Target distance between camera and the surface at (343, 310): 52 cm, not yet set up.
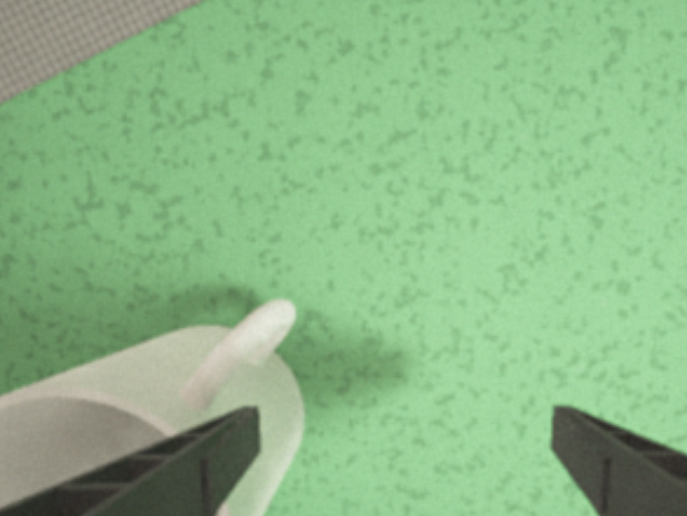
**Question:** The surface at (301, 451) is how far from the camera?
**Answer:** Roughly 23.1 cm.

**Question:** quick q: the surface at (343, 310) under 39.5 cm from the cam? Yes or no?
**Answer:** Yes.

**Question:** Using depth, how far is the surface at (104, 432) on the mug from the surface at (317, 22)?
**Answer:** Roughly 20.8 cm.

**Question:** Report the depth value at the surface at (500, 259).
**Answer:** Roughly 21.5 cm.

